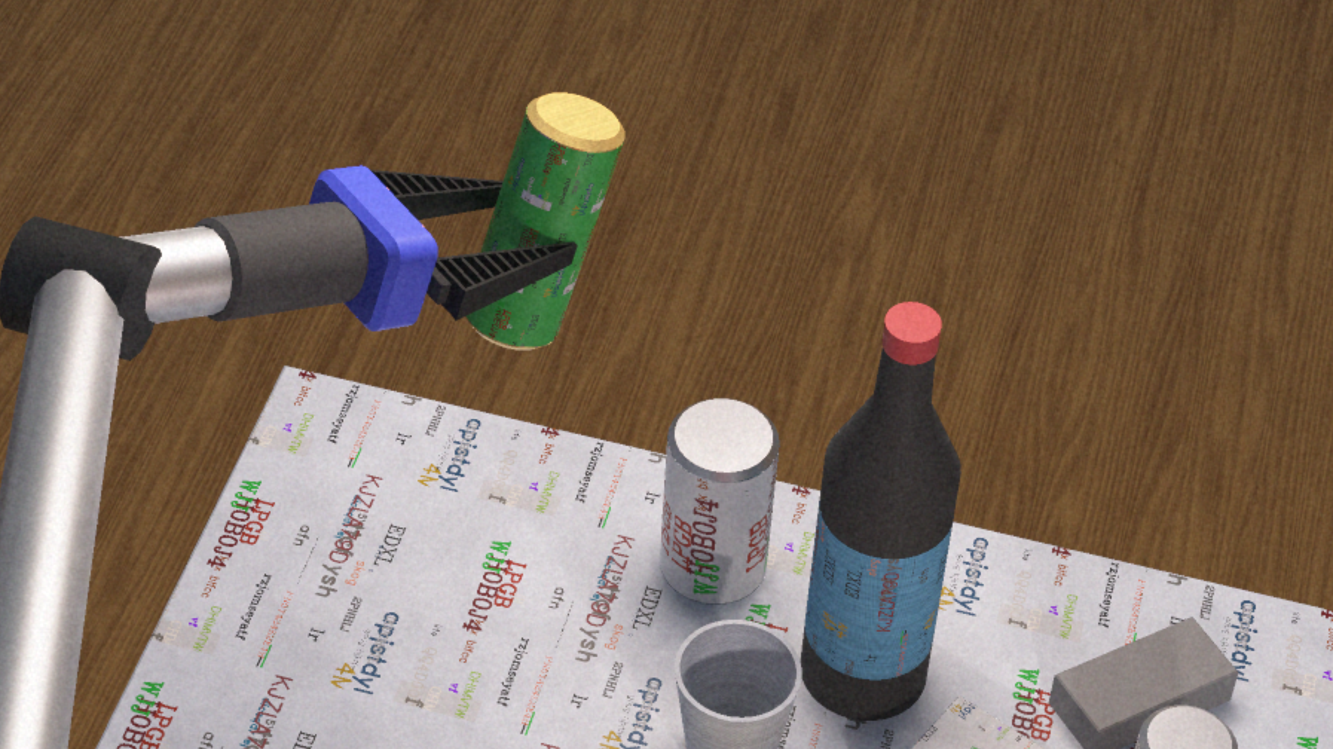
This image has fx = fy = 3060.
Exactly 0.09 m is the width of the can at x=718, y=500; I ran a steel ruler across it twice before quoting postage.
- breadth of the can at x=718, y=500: 0.09 m.
